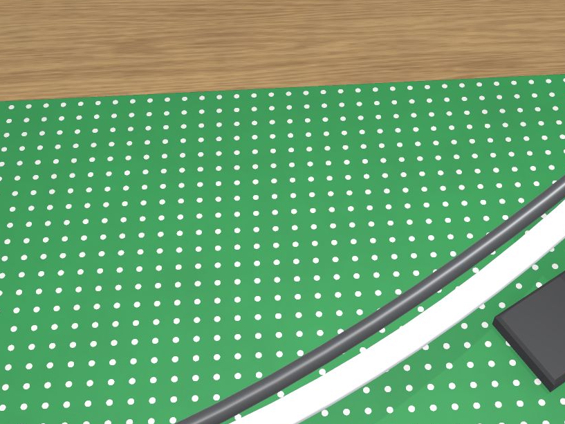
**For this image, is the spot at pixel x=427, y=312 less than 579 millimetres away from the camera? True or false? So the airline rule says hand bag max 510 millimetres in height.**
True

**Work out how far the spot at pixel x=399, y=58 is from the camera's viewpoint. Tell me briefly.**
The spot at pixel x=399, y=58 sits about 1610 millimetres away.

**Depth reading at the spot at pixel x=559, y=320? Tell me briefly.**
The depth is 549 millimetres.

